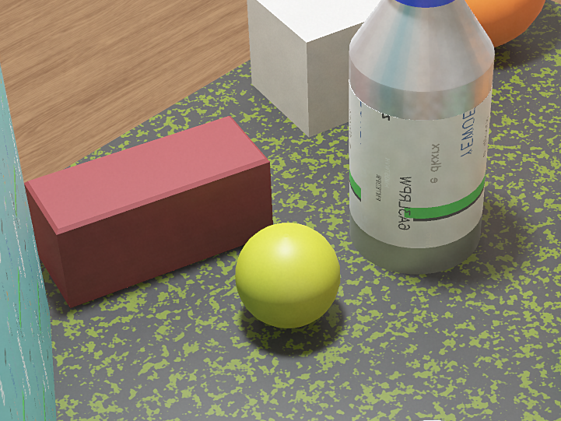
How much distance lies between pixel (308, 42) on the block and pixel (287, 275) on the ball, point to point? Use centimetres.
~14 cm
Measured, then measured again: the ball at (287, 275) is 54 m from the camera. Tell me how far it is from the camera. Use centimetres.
54 m can't be right. It looks like about 54.2 cm.
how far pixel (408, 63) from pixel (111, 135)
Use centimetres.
~170.8 cm
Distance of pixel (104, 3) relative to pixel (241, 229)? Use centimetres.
197.1 cm
